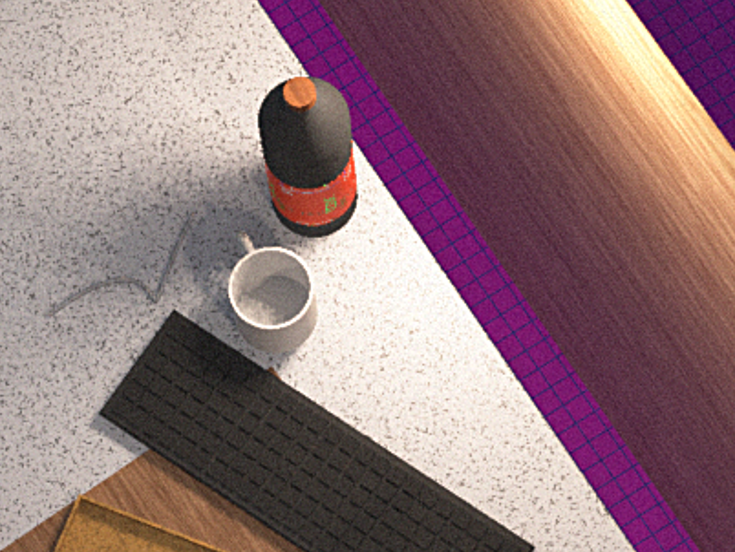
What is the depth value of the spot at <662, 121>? 3.35 m
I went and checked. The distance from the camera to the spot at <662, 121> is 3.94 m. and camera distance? 3.94 m
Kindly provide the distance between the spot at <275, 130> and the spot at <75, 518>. 0.53 m
